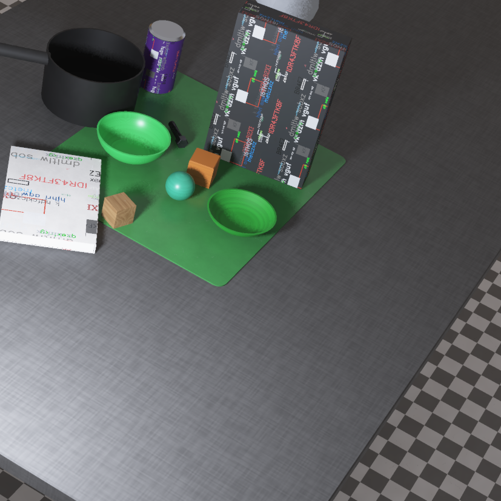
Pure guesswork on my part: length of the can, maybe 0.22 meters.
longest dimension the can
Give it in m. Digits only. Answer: 0.13
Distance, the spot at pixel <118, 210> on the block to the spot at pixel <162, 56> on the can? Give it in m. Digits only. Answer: 0.4
